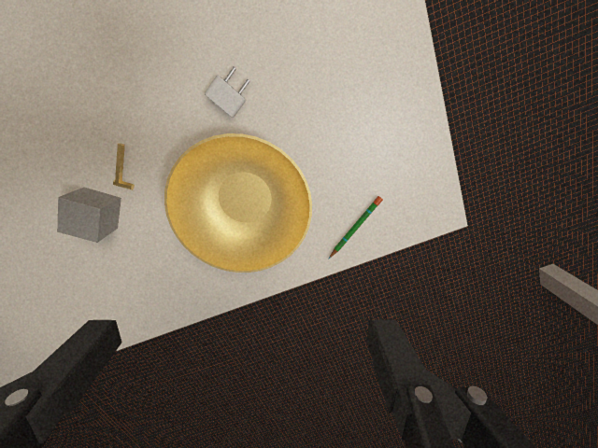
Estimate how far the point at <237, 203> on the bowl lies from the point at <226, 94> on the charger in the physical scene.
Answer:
approx. 132 millimetres
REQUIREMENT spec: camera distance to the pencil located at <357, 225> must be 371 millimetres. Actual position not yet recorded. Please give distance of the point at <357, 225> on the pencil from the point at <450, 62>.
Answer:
approx. 1116 millimetres
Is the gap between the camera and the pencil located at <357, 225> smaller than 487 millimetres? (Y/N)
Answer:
Y
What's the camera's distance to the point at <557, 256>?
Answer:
approx. 1490 millimetres
